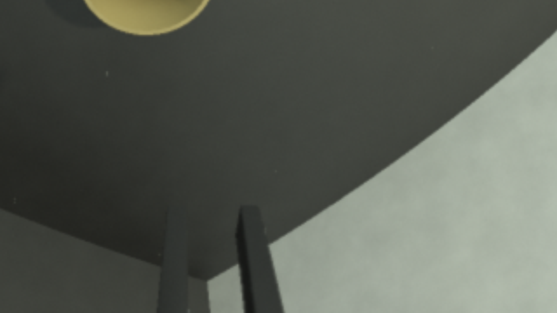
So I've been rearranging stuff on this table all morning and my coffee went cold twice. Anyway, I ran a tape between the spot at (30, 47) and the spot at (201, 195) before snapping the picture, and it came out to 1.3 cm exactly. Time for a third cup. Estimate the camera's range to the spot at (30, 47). 31.8 cm
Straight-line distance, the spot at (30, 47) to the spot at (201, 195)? I think there's been a mix-up: it looks like 29.4 cm, not 1.3 cm.
